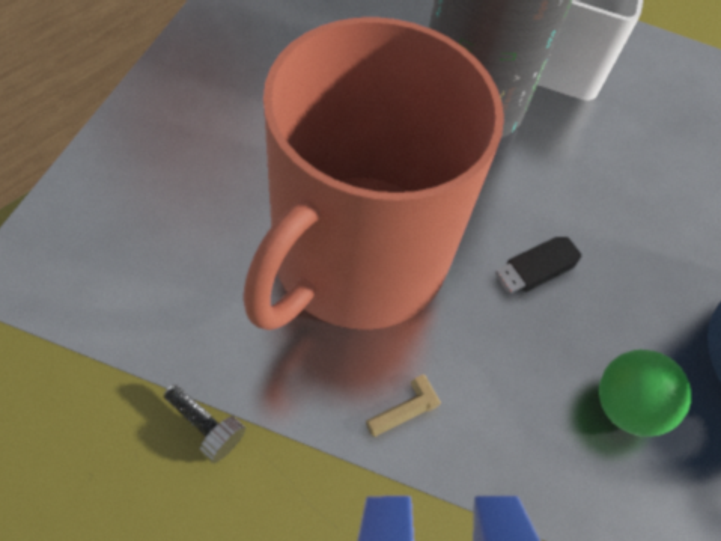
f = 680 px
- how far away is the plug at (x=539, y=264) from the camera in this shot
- Its depth is about 13.4 inches.
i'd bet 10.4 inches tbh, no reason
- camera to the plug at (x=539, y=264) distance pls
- The camera is 13.4 inches from the plug at (x=539, y=264).
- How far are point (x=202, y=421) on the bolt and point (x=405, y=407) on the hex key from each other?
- Roughly 3.4 inches in a straight line.
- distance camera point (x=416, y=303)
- Close to 12.4 inches.
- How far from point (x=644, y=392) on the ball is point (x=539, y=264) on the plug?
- Straight line: 3.4 inches.
